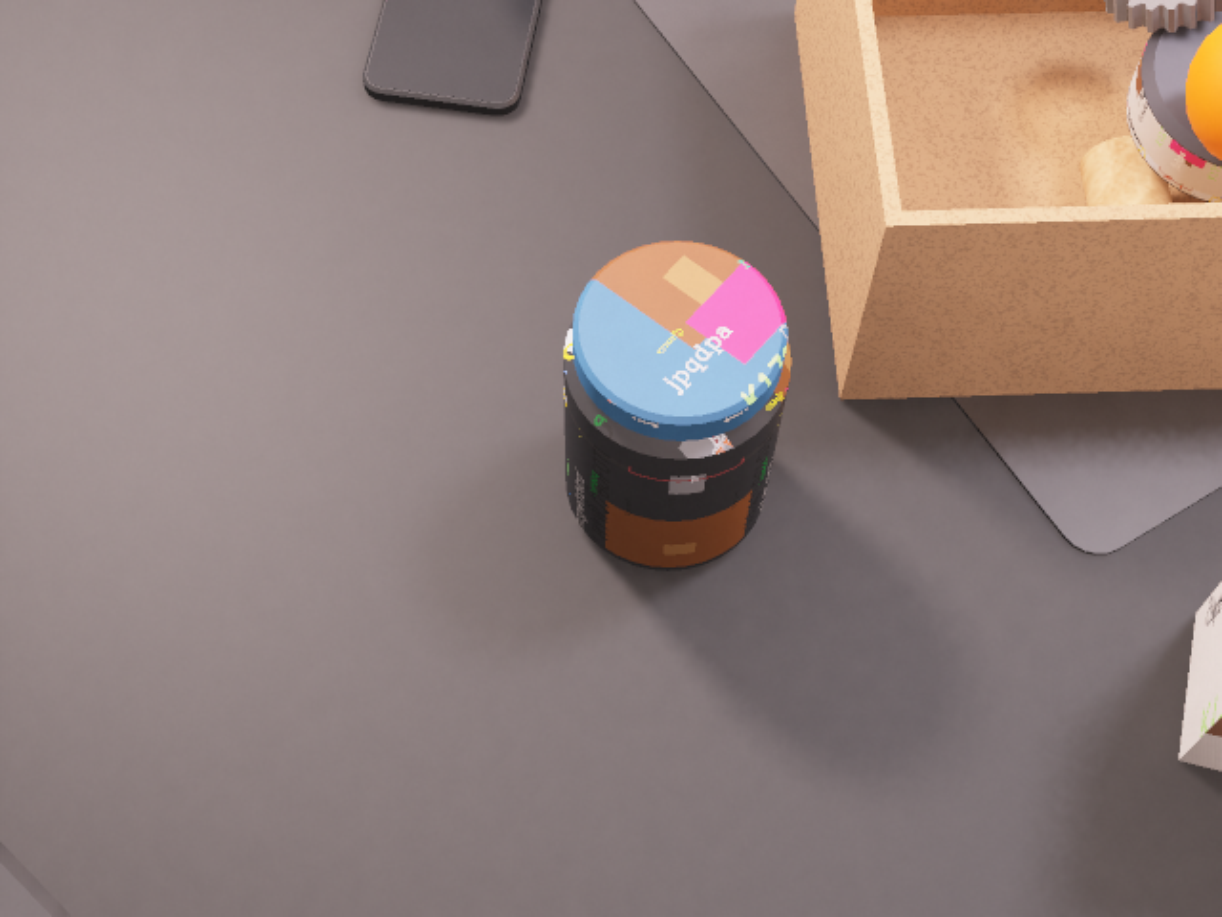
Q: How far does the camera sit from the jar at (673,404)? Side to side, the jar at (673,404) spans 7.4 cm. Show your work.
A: Real size = 7.4 cm (your figure)
Edge pixels: (564, 405), (783, 405)
Apparent size = 783 - 564 = 219 px
Focal length ~ 1770 px
Distance from the camera = focal length * real size / apparent size = 1770 * 7.4 / 219 = 59.8 cm
